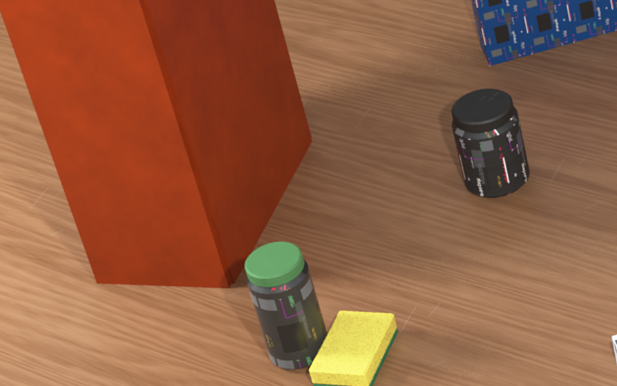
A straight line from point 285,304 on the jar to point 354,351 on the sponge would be 0.09 metres long.
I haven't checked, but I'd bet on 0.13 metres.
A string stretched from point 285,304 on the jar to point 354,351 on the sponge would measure 0.09 metres.
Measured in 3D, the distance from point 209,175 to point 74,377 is 0.27 metres.
